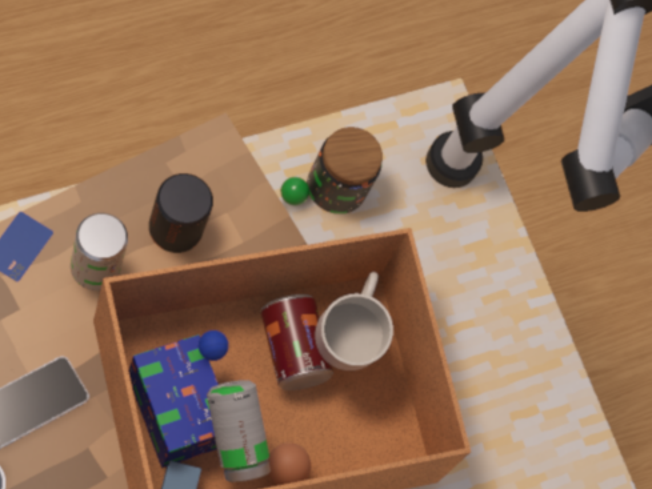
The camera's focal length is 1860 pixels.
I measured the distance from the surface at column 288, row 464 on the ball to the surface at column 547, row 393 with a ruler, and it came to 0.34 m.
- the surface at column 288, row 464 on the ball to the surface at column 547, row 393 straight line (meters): 0.34
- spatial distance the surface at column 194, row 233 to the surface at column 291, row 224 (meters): 0.14
